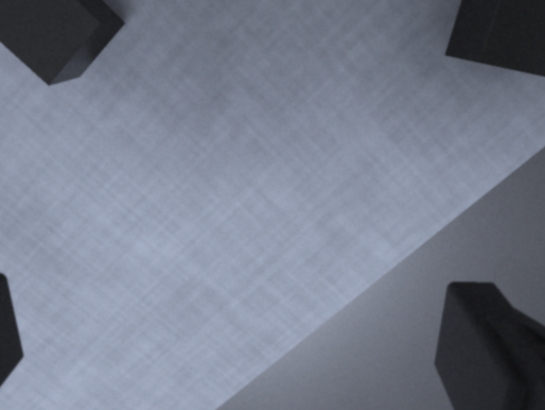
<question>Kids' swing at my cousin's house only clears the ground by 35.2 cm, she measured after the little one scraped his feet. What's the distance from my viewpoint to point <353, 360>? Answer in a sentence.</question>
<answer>The distance from the camera to point <353, 360> is 22.4 cm.</answer>
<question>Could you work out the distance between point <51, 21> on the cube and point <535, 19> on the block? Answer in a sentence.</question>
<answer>The Euclidean distance from point <51, 21> on the cube to point <535, 19> on the block measures 14 cm.</answer>
